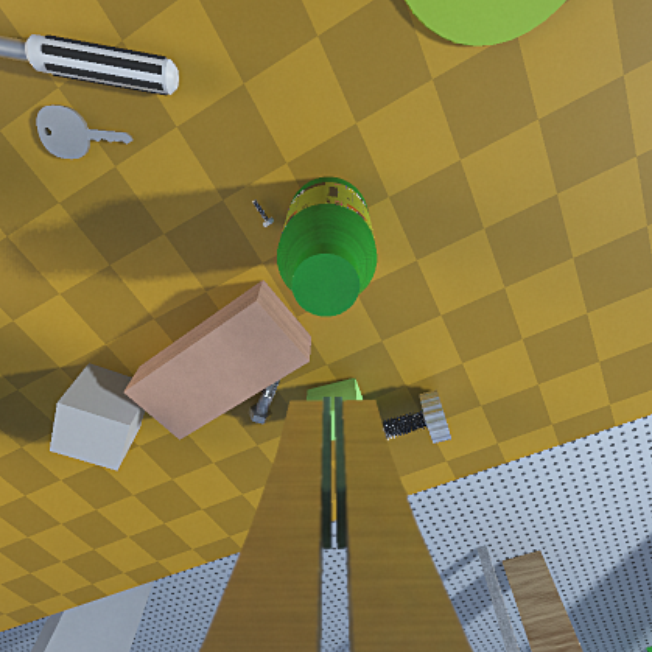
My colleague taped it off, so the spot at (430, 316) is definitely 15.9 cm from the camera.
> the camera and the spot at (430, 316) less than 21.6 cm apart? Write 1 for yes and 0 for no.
1
